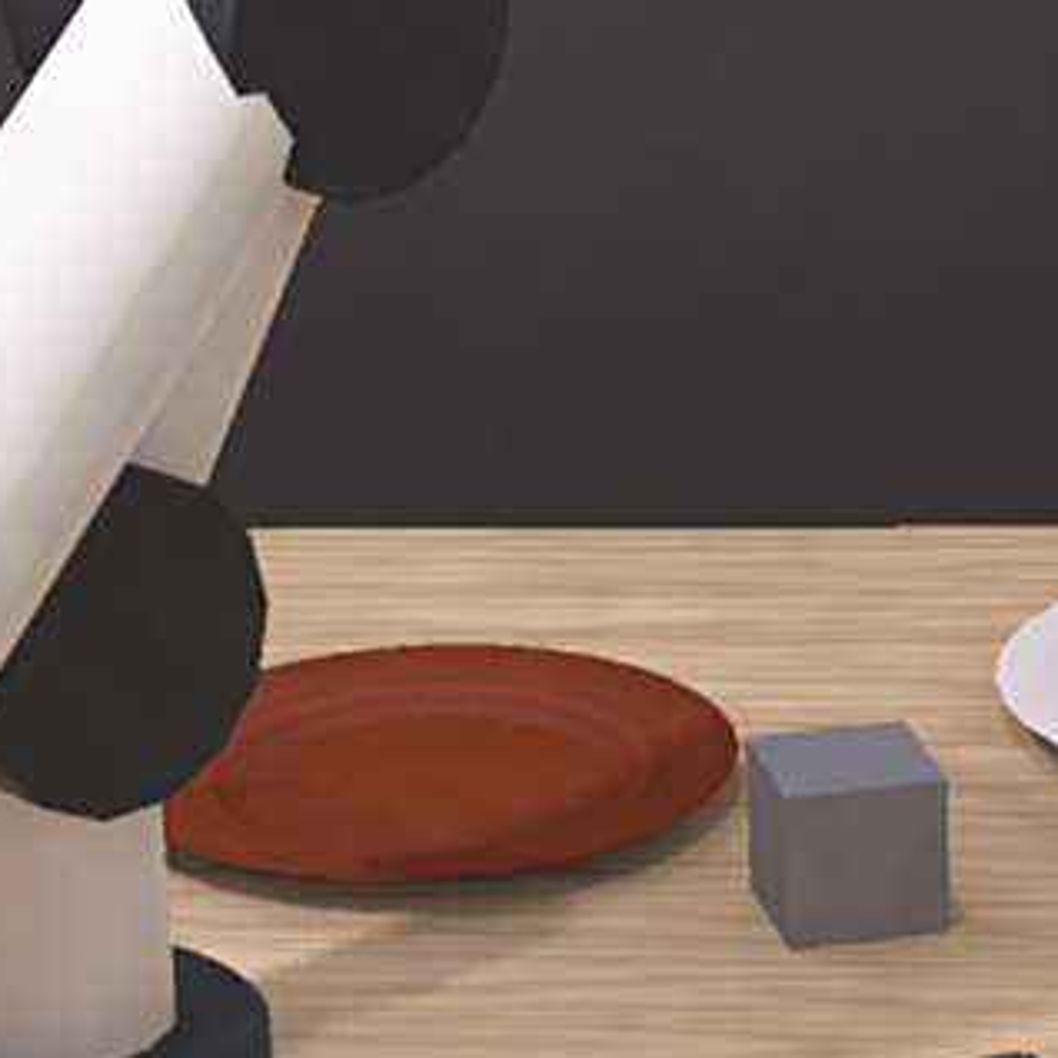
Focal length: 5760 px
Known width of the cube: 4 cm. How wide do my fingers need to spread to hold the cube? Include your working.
Actual size = 4.0 cm (as stated)
So the width is 4.0 cm.
